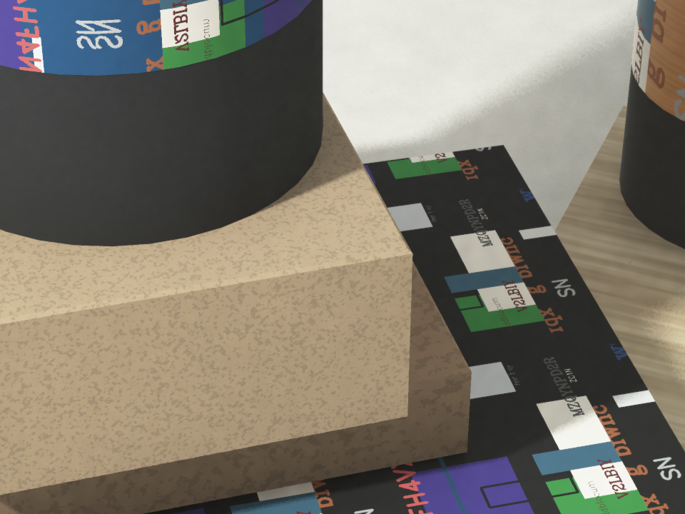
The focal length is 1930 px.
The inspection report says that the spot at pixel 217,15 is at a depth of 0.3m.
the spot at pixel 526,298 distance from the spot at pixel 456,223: 0.03m
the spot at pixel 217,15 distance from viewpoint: 0.3m
